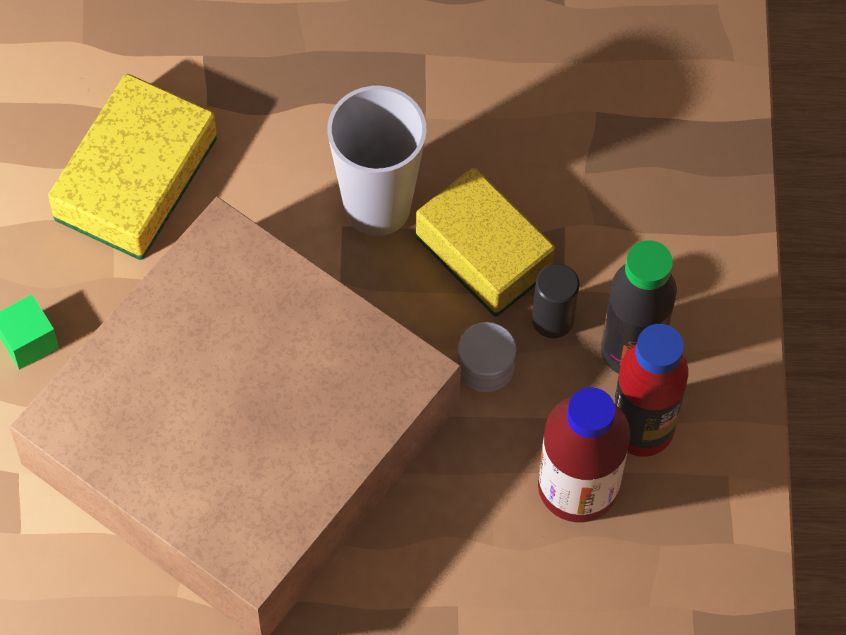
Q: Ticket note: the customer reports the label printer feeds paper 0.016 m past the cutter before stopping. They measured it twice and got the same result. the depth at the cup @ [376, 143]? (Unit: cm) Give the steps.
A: True size ≈ 6.2 cm
Edge pixels: (335, 169), (422, 150)
Size in the image = sqrt((422 - 335)^2 + (169 - 150)^2) = 89 px
Focal length ≈ 2670 px
Depth = focal length * true size / size in the image = 2670 * 6.2 / 89 = 186.0 cm
